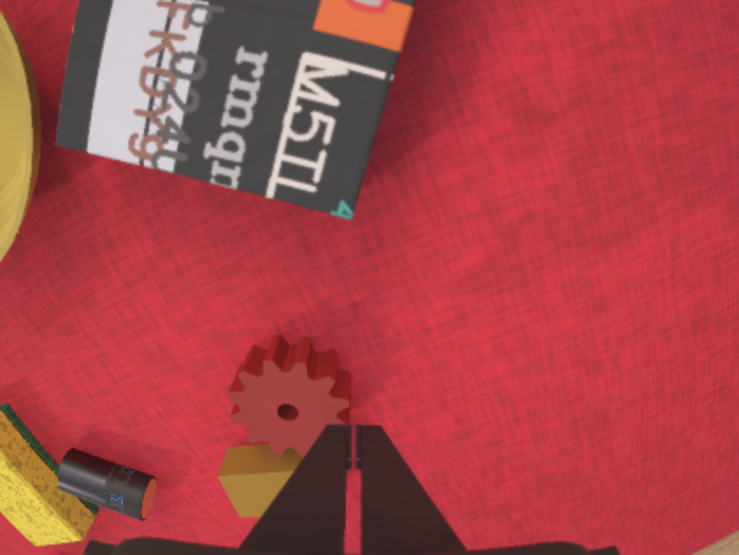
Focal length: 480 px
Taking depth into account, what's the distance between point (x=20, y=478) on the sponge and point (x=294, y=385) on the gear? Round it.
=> Straight line: 18 cm.
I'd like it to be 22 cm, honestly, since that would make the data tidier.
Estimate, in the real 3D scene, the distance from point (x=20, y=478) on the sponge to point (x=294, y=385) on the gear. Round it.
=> I get 18 cm.
